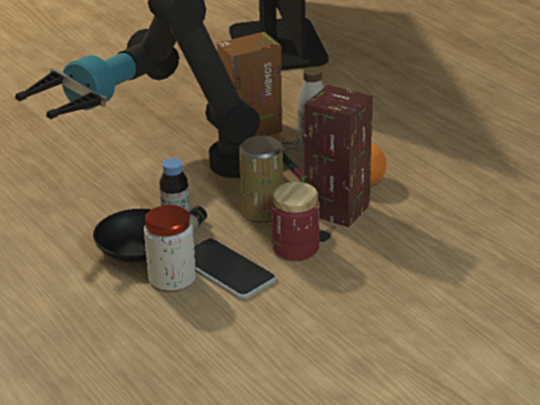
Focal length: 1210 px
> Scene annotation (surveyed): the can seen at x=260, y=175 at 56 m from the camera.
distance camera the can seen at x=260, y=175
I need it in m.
About 1.83 m, going by the photo. Is 56 m a typo?
